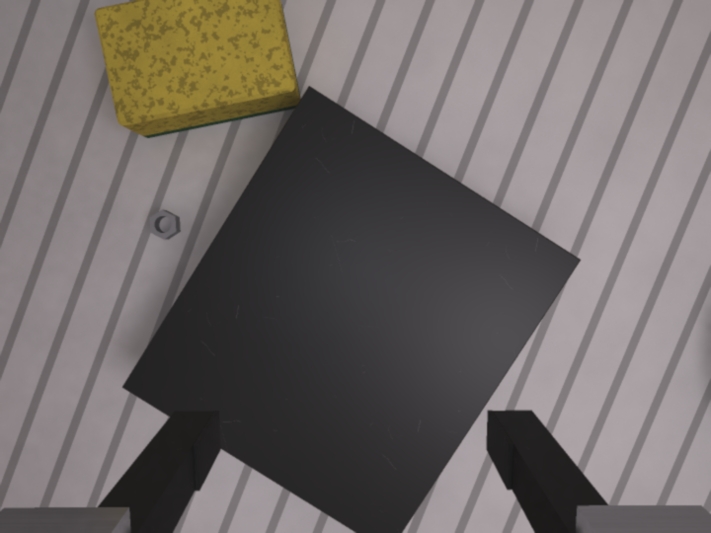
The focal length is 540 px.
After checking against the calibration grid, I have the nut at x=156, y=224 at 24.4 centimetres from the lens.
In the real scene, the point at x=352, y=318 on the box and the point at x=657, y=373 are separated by 14.9 centimetres, point to point.
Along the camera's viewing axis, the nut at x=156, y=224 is 24.4 centimetres out.
